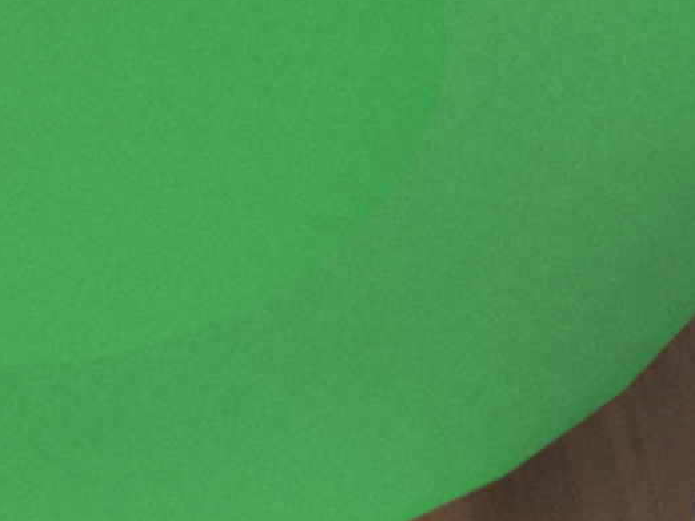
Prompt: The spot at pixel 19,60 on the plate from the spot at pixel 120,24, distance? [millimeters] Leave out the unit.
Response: 15

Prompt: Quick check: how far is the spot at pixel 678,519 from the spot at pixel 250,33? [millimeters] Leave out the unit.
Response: 89

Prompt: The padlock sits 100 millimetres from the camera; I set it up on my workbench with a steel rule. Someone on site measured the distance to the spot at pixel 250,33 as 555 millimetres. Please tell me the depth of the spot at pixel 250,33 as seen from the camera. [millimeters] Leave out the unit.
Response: 555

